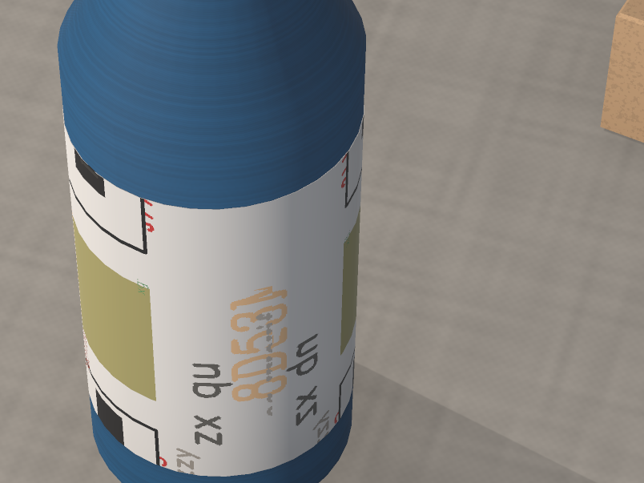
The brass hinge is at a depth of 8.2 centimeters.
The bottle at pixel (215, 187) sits 42.1 centimeters from the camera.
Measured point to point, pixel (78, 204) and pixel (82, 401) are 8.3 centimeters apart.
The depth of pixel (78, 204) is 44.8 centimeters.
